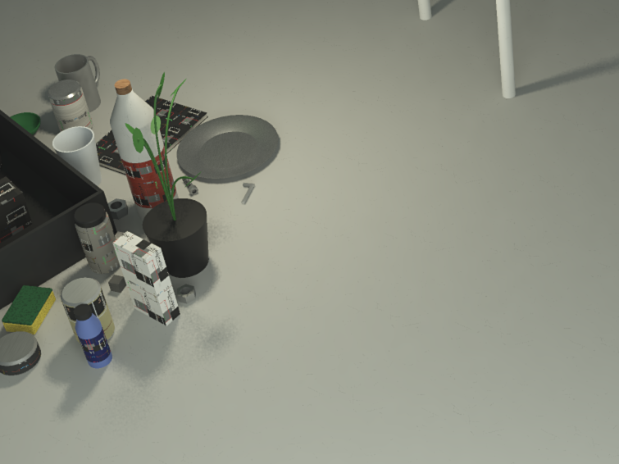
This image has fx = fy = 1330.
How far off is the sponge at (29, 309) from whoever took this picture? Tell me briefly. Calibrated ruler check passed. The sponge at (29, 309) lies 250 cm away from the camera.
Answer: That's 250 cm.
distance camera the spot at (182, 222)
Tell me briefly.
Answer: Depth: 250 cm.
